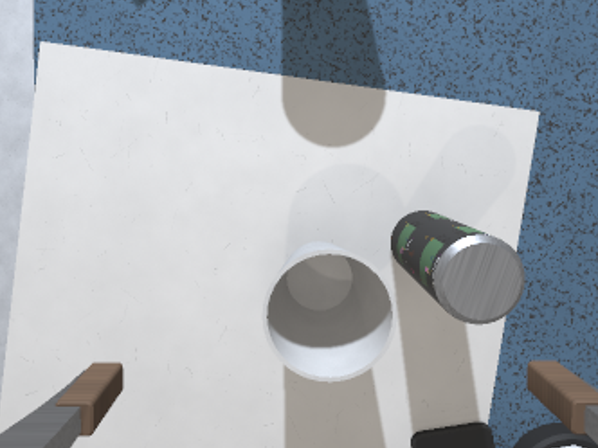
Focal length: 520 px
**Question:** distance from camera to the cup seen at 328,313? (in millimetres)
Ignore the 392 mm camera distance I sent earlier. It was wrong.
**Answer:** It's 432 mm away.

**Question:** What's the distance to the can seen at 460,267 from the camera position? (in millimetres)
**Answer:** Roughly 304 mm from the viewpoint.

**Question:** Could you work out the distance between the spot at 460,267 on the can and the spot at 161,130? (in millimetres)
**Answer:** I'd say 256 mm.

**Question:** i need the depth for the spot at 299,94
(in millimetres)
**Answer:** That's 419 mm.

